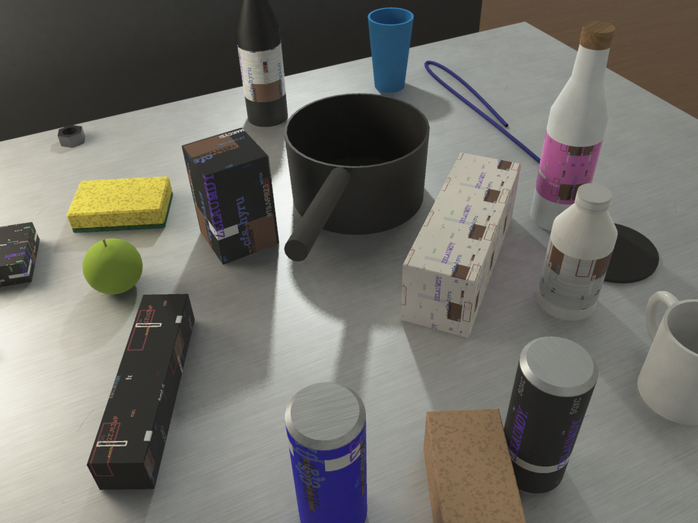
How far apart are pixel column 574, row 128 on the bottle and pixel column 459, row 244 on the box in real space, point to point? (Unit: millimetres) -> Around 180 millimeters.
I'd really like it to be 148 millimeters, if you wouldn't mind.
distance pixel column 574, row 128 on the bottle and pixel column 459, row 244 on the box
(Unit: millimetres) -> Estimated: 180 millimeters.
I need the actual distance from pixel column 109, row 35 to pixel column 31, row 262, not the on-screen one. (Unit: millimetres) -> Looks like 509 millimeters.
